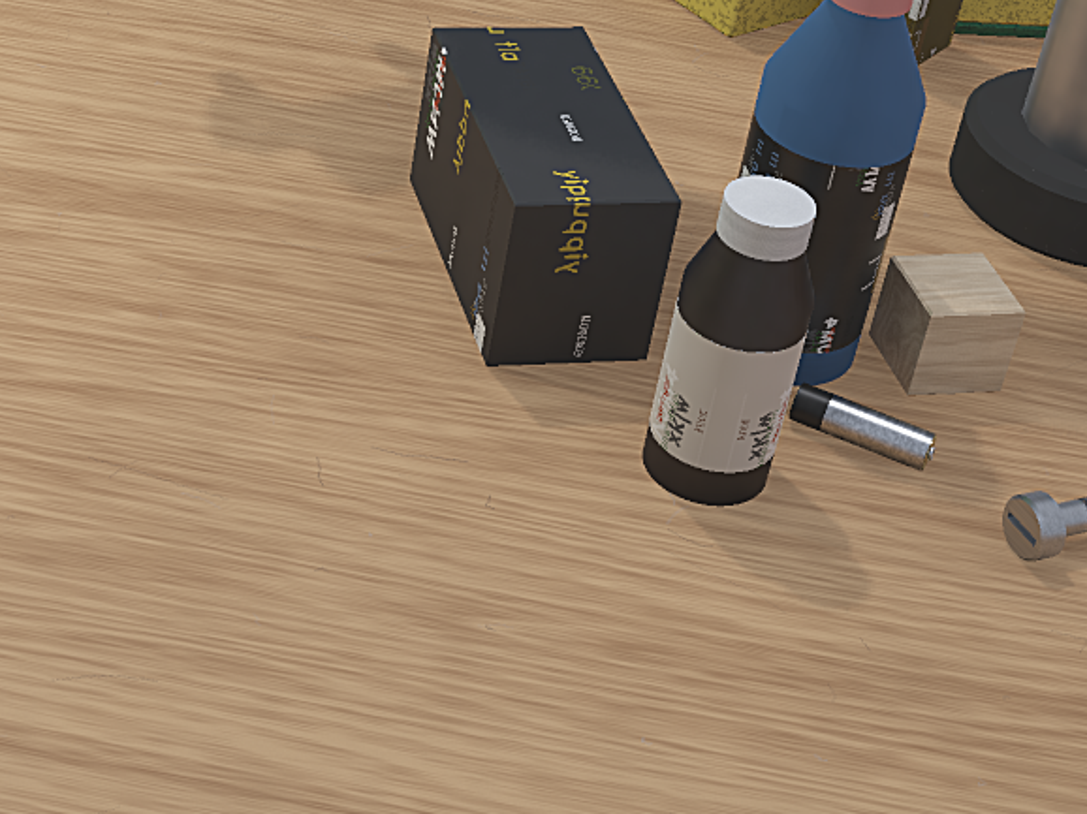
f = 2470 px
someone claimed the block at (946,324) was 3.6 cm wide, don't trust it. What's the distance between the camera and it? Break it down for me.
True size ≈ 5.6 cm
Edge pixels: (871, 324), (1022, 324)
Size in the image = 1022 − 871 = 151 px
Distance = focal length × true size / size in the image = 2470 × 5.6 / 151 = 91.6 cm
